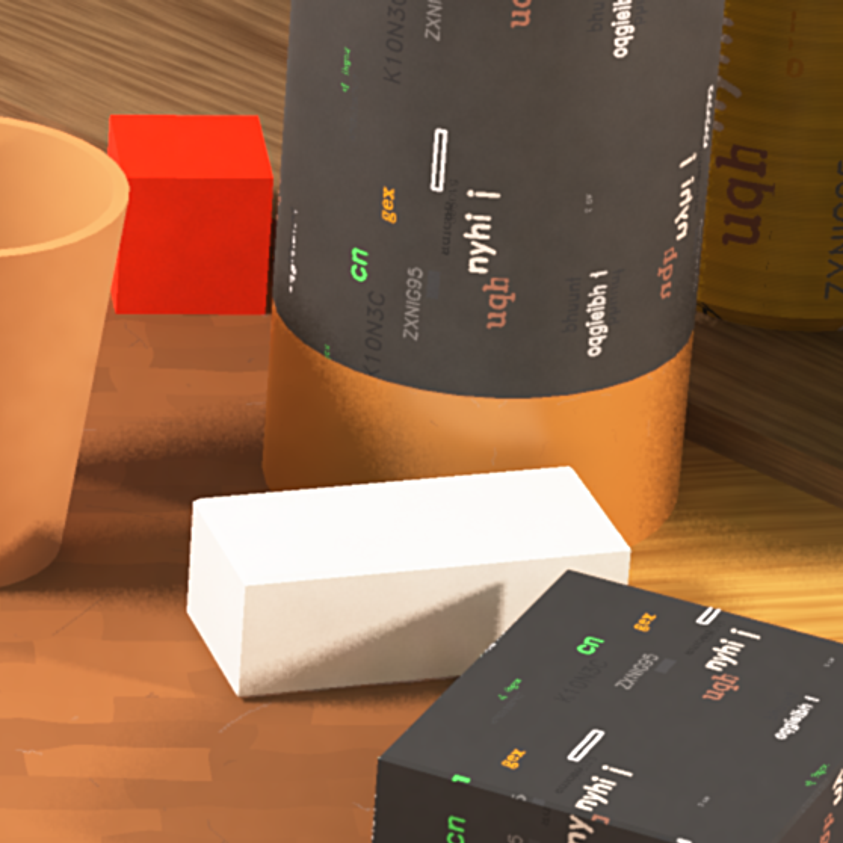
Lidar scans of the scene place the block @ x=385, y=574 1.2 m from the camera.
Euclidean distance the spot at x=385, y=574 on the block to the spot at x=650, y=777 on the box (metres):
0.08
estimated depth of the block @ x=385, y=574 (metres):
1.2
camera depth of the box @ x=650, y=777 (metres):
1.14
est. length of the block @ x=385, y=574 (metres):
0.08
